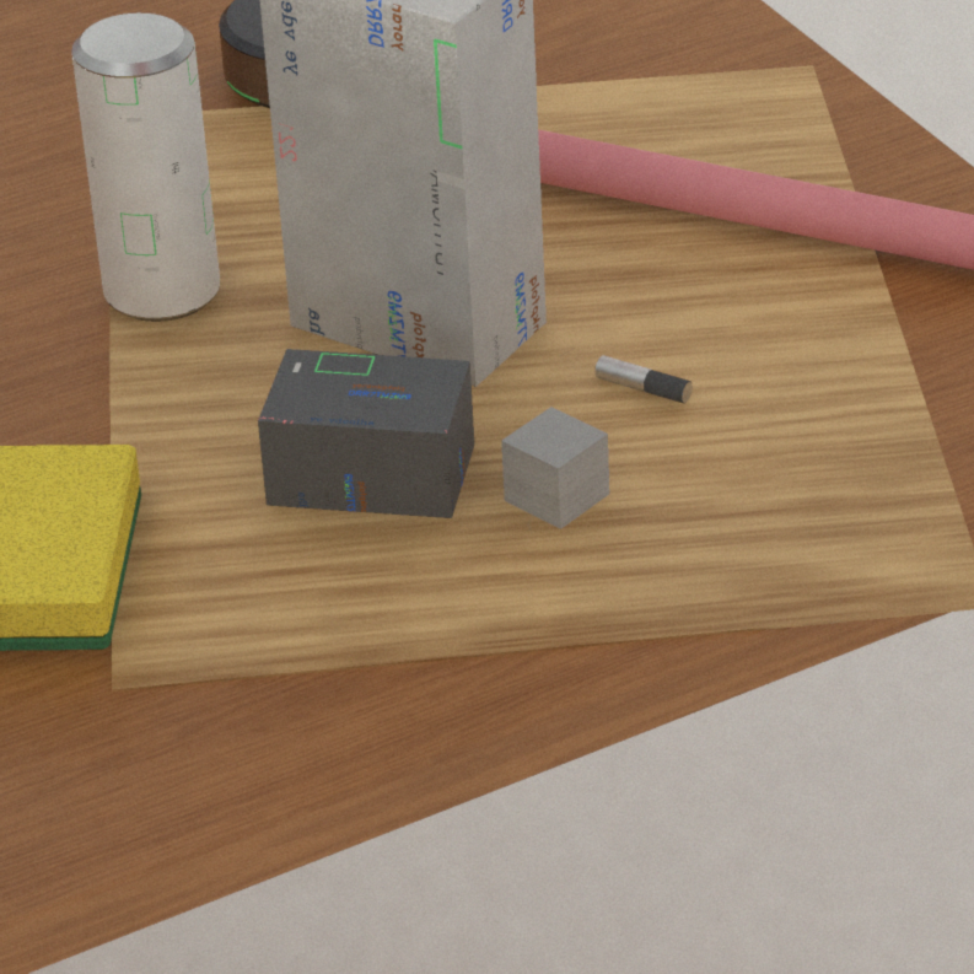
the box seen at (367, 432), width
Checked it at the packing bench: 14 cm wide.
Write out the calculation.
Physical size = 14.0 cm (your figure)
Answer: 14.0 cm
